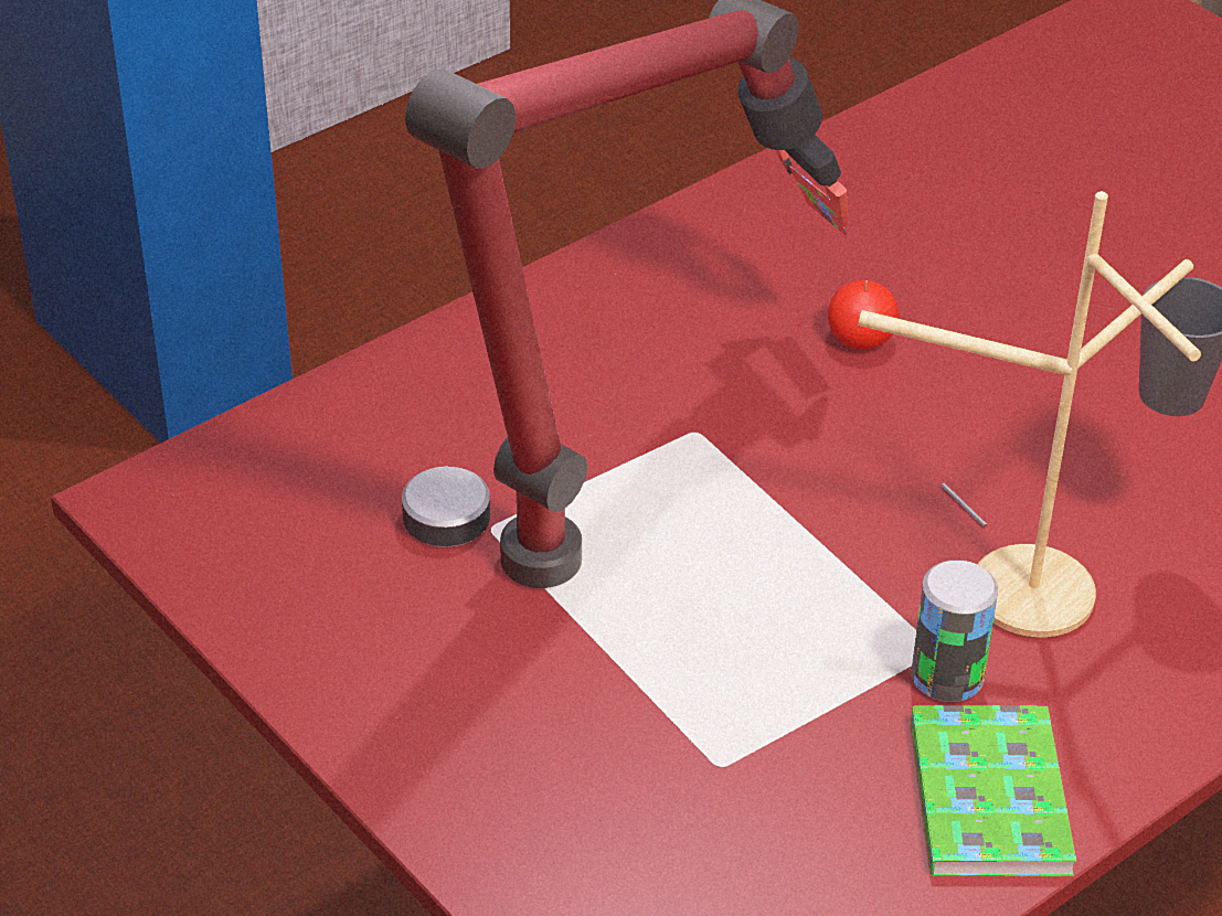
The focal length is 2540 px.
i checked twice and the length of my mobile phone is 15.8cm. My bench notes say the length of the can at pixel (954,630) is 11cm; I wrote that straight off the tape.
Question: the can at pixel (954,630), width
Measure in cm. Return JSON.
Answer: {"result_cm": 5}

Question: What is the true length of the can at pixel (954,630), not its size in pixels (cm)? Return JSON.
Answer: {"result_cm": 11}

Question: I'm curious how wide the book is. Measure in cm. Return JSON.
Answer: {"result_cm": 10}

